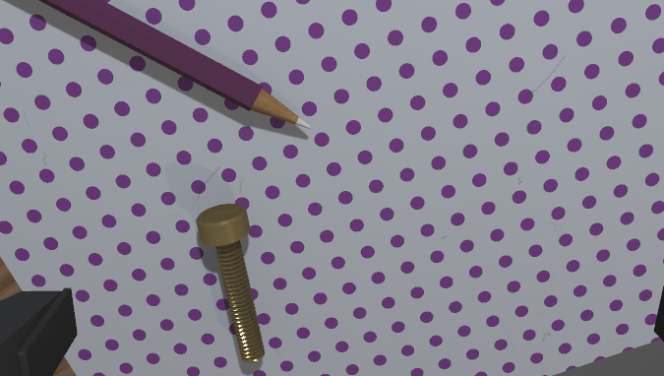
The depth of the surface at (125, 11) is 168 mm.
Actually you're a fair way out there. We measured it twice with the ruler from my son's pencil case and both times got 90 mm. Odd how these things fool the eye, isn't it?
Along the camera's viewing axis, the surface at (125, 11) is 90 mm out.
